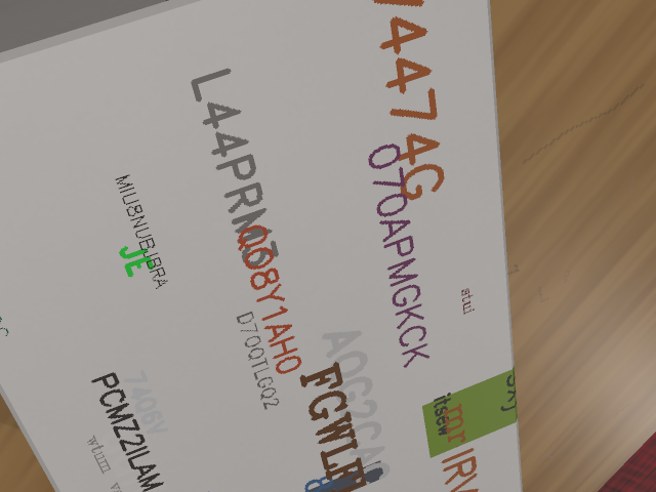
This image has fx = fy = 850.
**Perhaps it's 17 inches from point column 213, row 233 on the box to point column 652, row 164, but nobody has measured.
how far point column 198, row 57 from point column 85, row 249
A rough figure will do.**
1 inch

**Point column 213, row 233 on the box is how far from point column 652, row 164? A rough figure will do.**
5 inches

